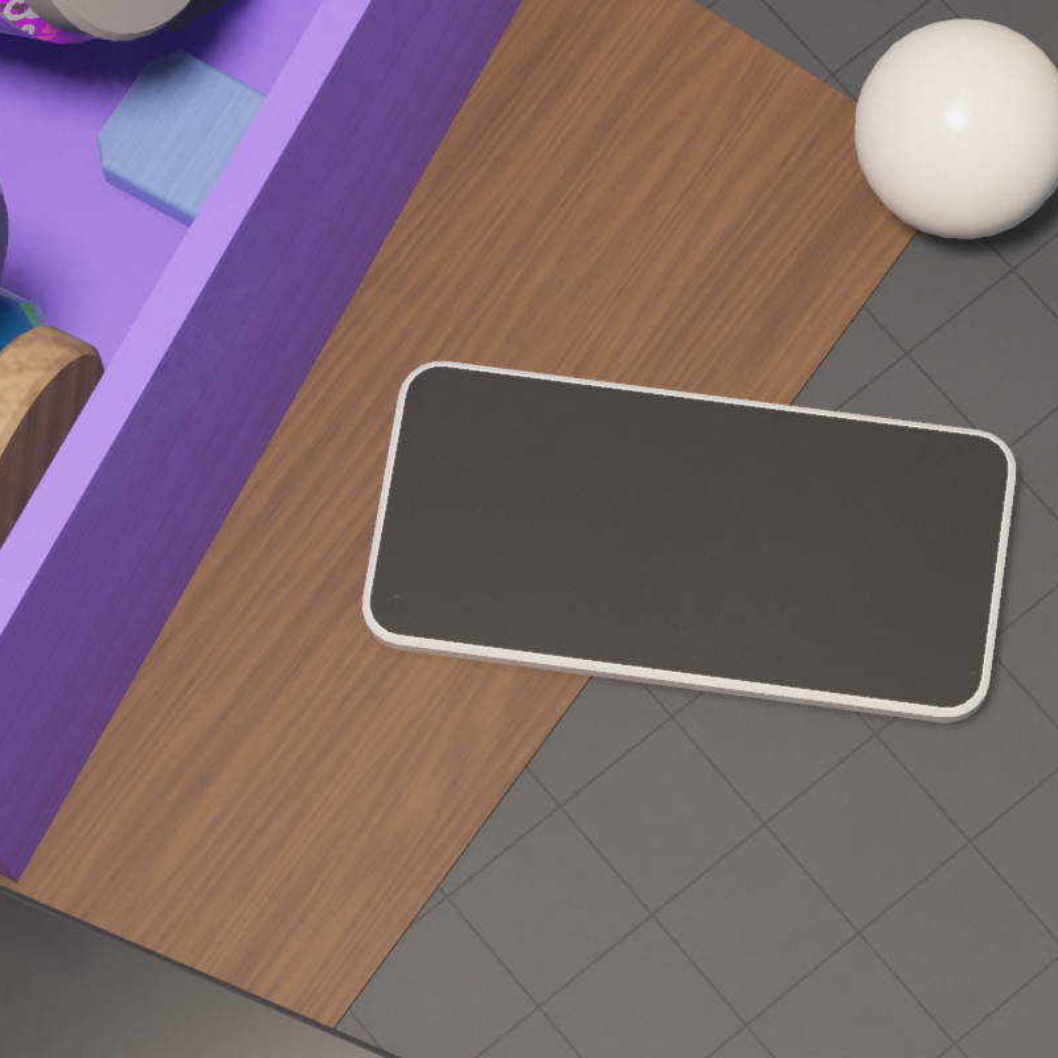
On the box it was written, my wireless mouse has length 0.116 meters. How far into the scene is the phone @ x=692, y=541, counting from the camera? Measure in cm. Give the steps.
Real size ≈ 16.1 cm
Edges: (380, 501), (1002, 581)
Size in pixels = √((1002 − 380)² + (581 − 501)²) = 627 px
Focal length ≈ 4450 px
Distance = focal length × real size / size in pixels = 4450 × 16.1 / 627 = 114.3 cm
